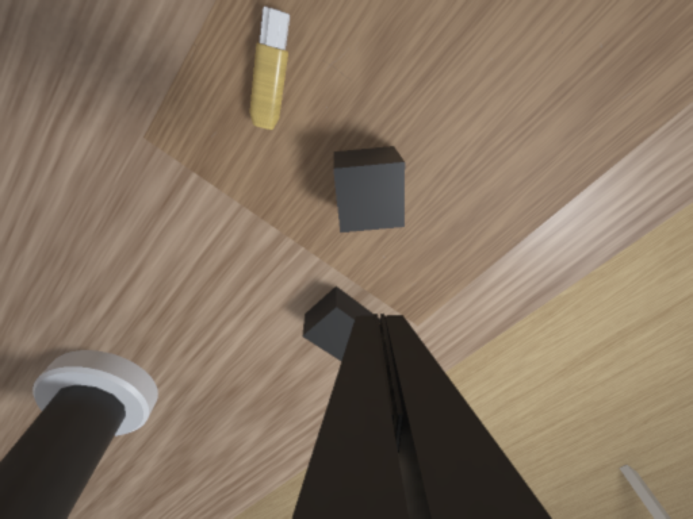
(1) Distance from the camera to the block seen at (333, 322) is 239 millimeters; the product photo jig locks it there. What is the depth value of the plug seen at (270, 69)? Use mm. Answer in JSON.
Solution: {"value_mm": 170}
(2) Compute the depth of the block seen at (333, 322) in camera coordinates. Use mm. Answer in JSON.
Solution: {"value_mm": 239}
